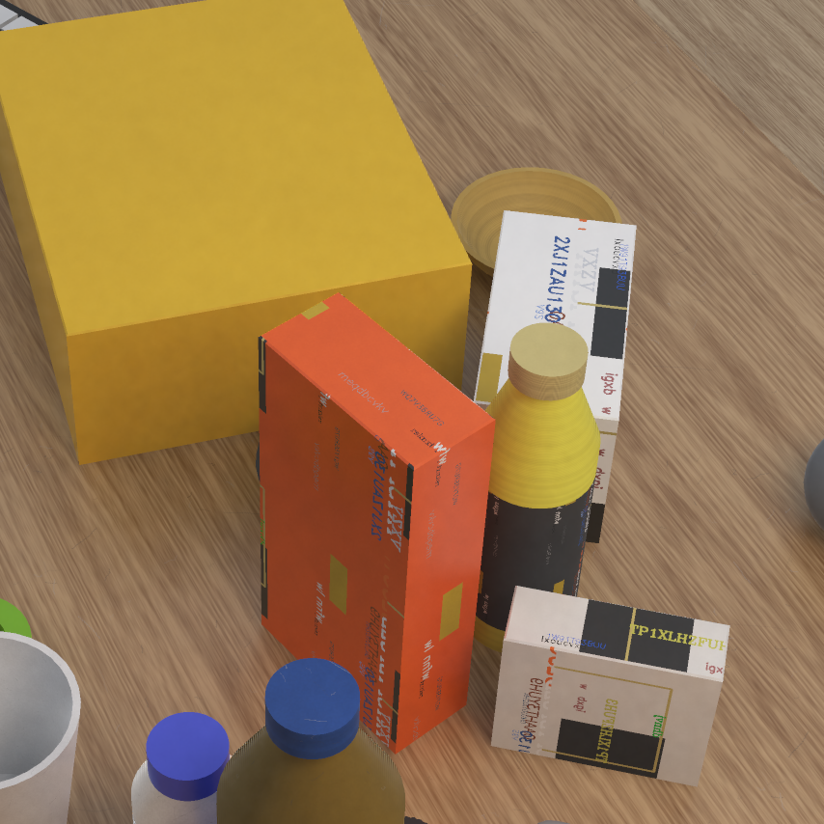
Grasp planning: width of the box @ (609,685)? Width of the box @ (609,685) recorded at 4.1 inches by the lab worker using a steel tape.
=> The box @ (609,685) has a width of 4.1 inches.
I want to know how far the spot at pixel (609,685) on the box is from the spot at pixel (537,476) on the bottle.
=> A string stretched from the spot at pixel (609,685) on the box to the spot at pixel (537,476) on the bottle would measure 4.2 inches.
